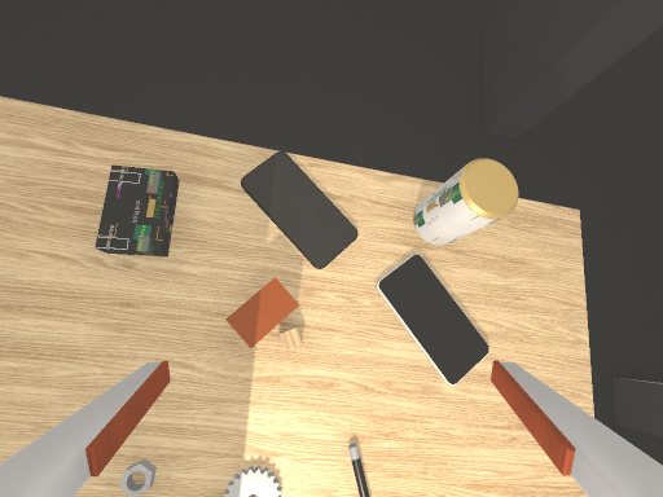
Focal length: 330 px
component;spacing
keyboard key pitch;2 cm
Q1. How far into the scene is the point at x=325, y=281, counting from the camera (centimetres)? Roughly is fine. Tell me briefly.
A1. About 41 cm from the camera.

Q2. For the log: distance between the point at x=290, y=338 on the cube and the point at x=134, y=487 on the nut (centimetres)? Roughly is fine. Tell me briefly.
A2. Looks like 20 cm.

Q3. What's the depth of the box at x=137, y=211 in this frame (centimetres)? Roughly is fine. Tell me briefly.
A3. That's 36 cm.

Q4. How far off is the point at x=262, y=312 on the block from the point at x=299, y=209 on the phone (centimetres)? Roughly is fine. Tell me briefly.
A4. Roughly 14 cm in a straight line.

